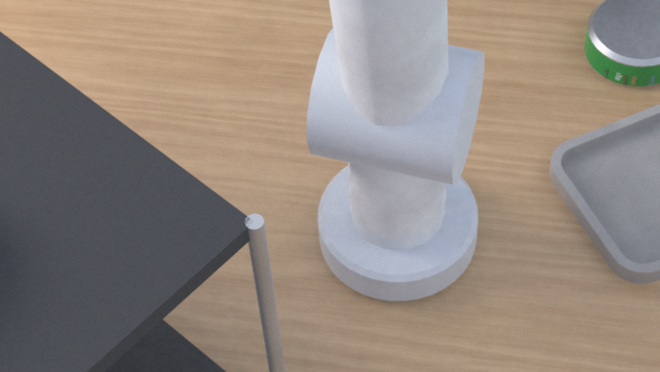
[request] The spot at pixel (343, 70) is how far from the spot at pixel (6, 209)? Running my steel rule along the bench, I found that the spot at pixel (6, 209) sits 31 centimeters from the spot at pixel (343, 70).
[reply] I'll go with the given 31 centimeters.
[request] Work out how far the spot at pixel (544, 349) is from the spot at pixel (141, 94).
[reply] It comes to 55.1 centimeters.
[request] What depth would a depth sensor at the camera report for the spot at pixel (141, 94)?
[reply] 156.3 centimeters.
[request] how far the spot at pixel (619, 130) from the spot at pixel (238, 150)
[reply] 41.8 centimeters
